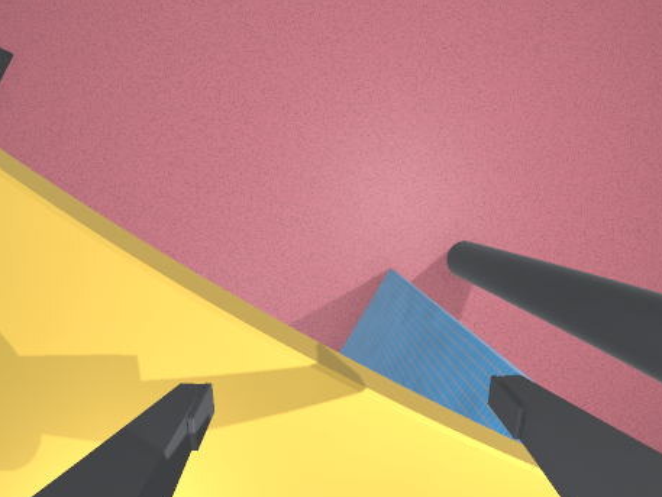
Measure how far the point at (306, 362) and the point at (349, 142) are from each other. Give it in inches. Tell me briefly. About 37.3 inches apart.
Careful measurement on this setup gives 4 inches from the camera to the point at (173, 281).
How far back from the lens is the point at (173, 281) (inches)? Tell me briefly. The depth is 4 inches.
